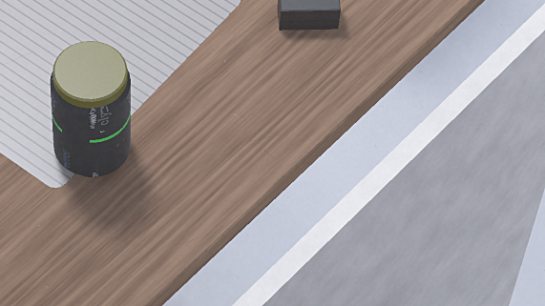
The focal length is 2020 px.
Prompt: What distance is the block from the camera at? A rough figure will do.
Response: The camera is 217 centimeters from the block.

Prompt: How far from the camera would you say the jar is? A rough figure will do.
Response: The jar sits about 199 centimeters away.

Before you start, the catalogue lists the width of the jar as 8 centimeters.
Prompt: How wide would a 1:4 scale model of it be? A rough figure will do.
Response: That would be 2 centimeters.

